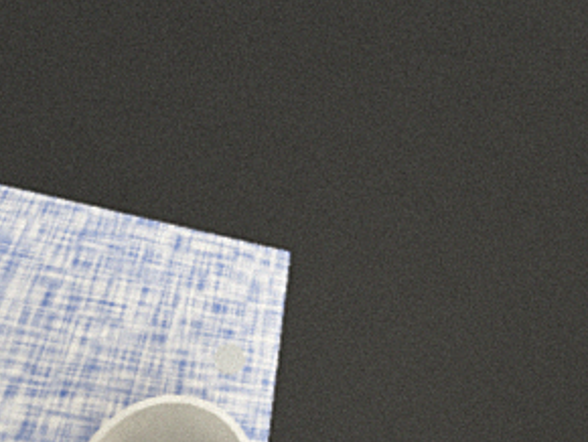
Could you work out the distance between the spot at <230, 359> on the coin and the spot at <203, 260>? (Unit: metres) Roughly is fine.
Approximately 0.07 meters.
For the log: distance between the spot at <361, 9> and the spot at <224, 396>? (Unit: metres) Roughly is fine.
~2.03 meters
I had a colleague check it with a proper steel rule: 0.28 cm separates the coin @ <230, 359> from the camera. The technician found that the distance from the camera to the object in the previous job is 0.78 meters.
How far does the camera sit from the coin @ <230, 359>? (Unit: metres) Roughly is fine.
I think there's been a mix-up: it looks like 0.28 meters, not 0.28 cm.
